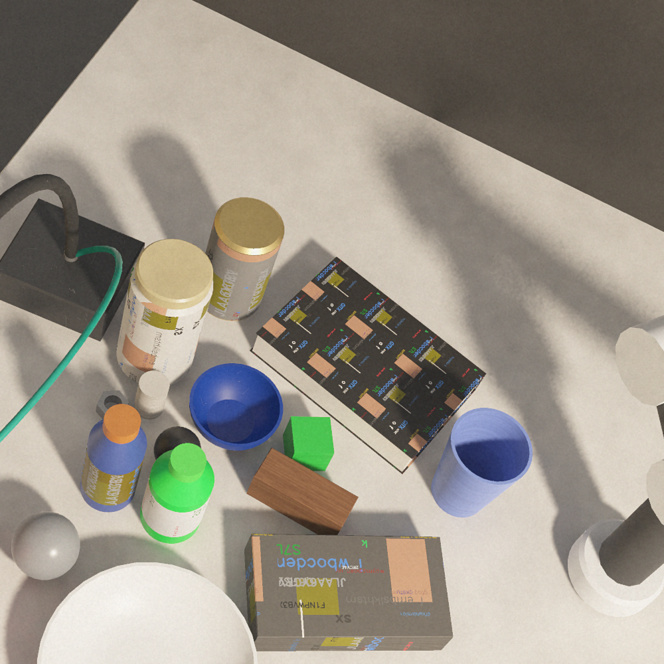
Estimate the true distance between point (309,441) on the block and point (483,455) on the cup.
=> 16.9 cm.
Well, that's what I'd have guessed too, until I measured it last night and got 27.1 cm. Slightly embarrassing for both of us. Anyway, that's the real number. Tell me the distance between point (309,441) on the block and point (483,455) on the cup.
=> 27.1 cm.
